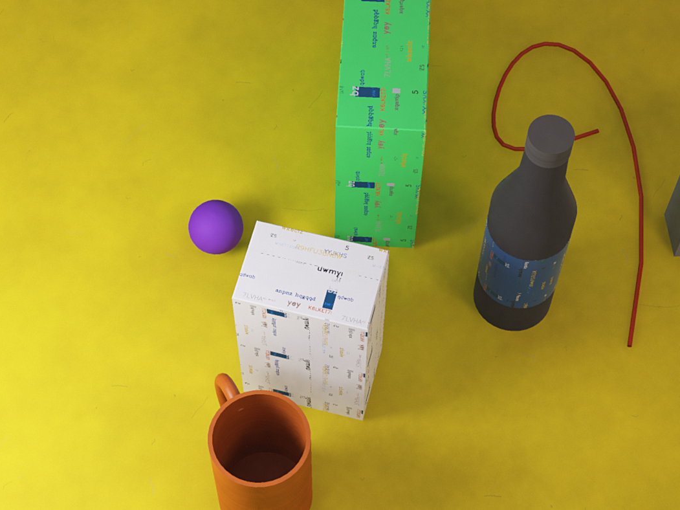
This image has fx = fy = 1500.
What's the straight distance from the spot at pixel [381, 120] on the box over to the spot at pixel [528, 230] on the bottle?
12.6 centimetres.
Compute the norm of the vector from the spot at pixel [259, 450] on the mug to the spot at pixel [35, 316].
20.9 centimetres.
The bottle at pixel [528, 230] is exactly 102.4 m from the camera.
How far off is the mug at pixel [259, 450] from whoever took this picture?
109.7 centimetres.
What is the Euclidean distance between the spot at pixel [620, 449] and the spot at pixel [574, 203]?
19.7 centimetres.
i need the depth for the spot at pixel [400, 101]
104.7 centimetres.
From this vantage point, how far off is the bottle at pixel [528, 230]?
About 102.4 centimetres, going by the photo. Is 102.4 m a typo?
